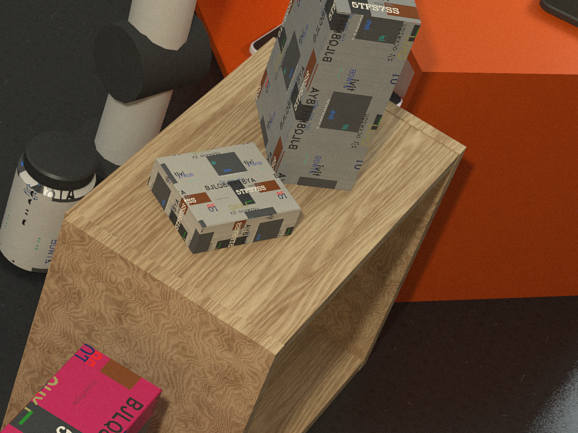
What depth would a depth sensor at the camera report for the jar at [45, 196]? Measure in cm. 161 cm
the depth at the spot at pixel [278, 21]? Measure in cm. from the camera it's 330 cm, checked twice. 330 cm
